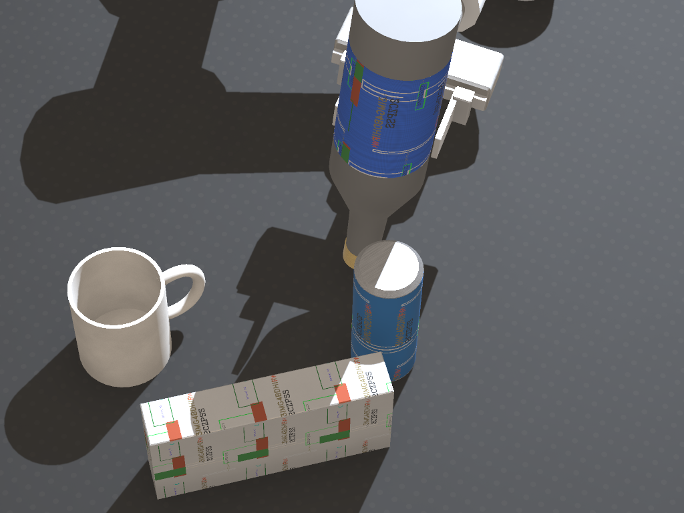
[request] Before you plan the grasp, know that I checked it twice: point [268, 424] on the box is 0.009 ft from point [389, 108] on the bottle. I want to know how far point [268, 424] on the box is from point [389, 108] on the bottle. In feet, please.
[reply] 0.009 ft can't be right. It looks like about 0.8 ft.
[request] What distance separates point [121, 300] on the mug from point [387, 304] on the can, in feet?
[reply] I'd say 0.8 ft.
